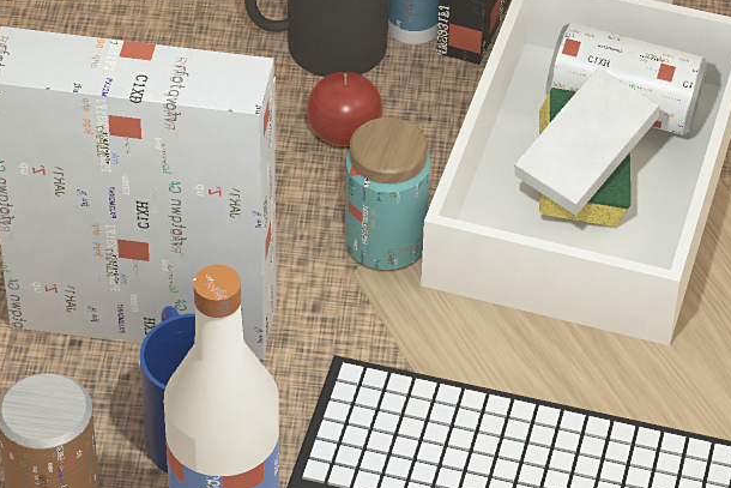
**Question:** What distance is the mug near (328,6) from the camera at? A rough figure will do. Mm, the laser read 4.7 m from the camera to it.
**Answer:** Based on your figure, 4.7 m.

